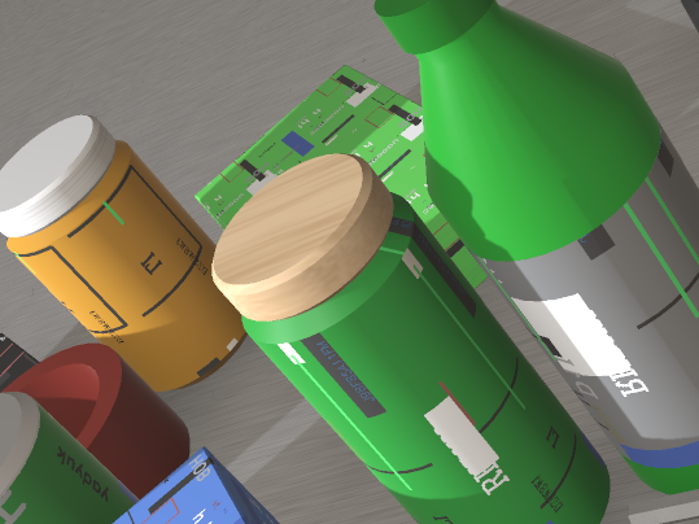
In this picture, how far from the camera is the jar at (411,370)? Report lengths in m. 0.421 m
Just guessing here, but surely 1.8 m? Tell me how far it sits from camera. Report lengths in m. 0.421 m
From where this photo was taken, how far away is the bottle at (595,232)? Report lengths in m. 0.402 m
